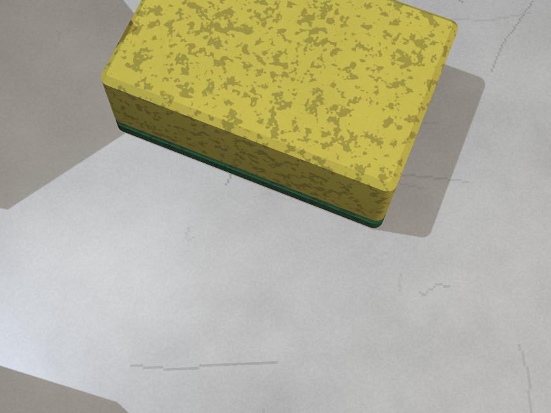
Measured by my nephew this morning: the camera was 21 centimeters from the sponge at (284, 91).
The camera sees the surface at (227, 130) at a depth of 20.8 centimeters.
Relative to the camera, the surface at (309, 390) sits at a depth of 21.5 centimeters.
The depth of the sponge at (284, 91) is 21 centimeters.
